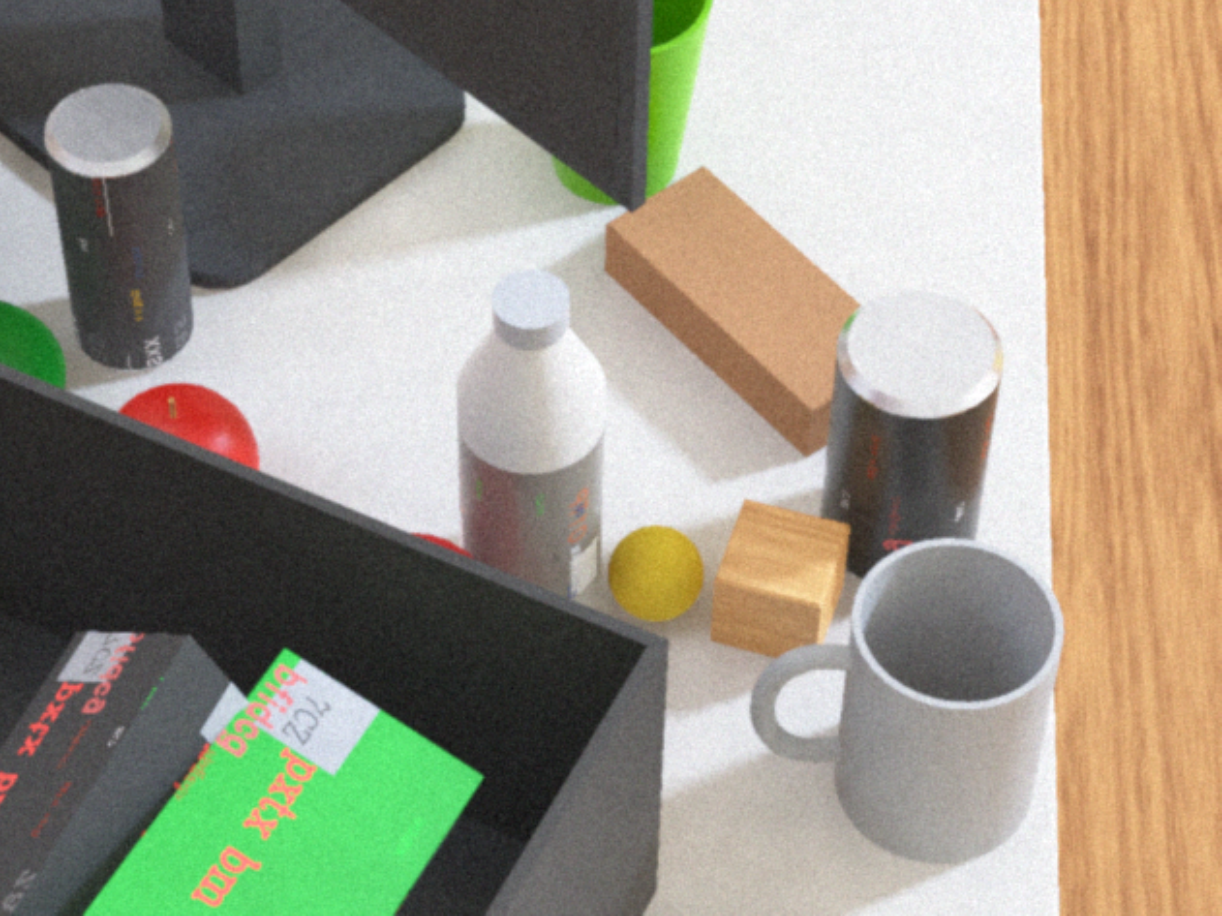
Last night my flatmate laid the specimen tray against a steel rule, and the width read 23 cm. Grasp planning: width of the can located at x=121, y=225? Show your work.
Depth ≈ 153.3 cm
Edges: (60, 235), (181, 220)
Size in the image = sqrt((181 - 60)^2 + (235 - 220)^2) = 122 px
Focal length ≈ 3620 px
Actual size = depth * size in the image / focal length = 153.3 * 122 / 3620 = 5.2 cm
